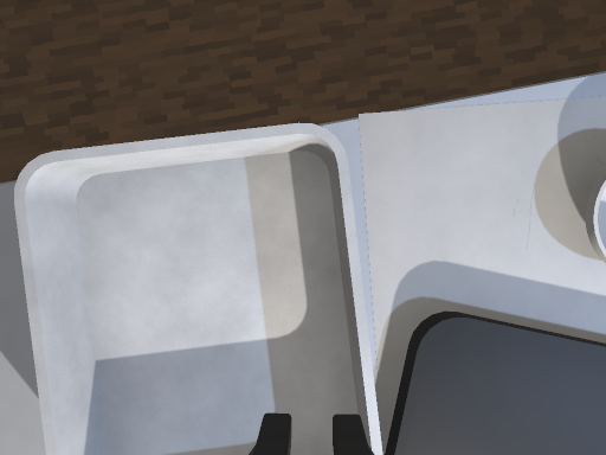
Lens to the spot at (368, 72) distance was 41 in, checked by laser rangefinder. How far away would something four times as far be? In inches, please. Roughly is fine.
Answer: 164 in
